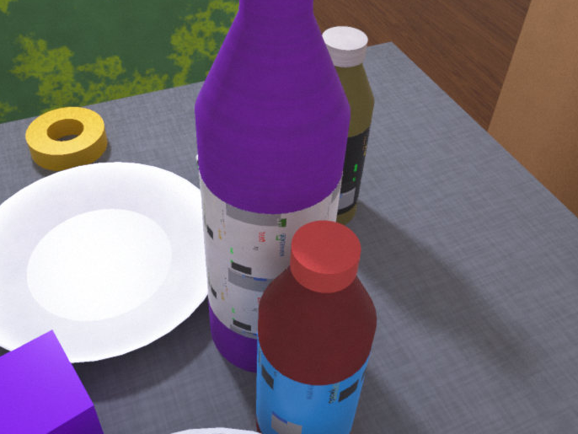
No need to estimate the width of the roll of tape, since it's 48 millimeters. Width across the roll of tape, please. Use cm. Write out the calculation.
Physical span = 4.8 cm (as stated)
There's nothing to calculate: the width is 4.8 cm.
